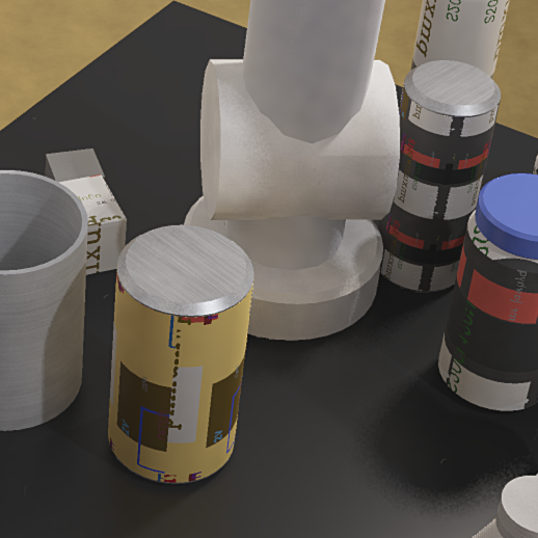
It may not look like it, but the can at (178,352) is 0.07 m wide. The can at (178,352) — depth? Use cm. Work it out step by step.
Physical size = 7.0 cm, as given
Opposite edges: (112, 350), (244, 358)
Size in pixels = sqrt((244 - 112)^2 + (358 - 350)^2) = 132 px
Focal length ≈ 1610 px
Distance from the camera = focal length * physical size / size in pixels = 1610 * 7.0 / 132 = 85.4 cm
